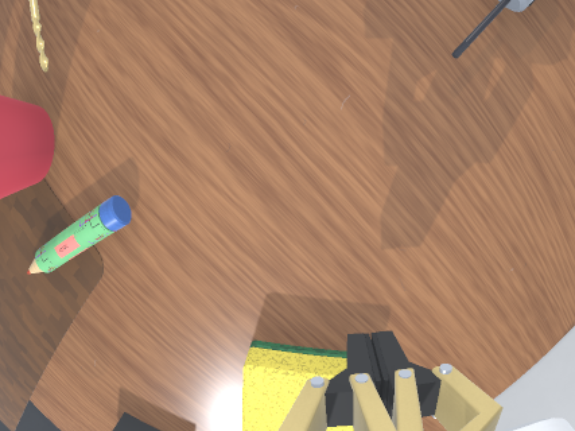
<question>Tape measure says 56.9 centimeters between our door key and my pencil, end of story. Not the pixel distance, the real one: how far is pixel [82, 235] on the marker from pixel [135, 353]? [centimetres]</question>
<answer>approx 8.9 centimeters</answer>
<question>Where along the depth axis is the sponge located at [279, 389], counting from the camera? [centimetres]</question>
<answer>Roughly 15.2 centimeters.</answer>
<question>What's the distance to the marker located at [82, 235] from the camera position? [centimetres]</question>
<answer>15.3 centimeters, roughly.</answer>
